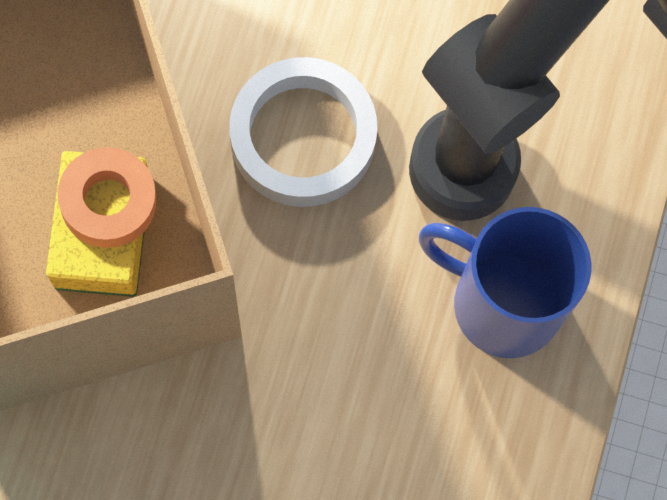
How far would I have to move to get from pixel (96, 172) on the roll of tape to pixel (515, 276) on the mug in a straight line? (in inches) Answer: Approx. 11.7 in
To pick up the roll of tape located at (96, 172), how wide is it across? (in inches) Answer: Approx. 2.5 in
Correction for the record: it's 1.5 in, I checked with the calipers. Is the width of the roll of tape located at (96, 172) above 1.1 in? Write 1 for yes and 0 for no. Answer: 1
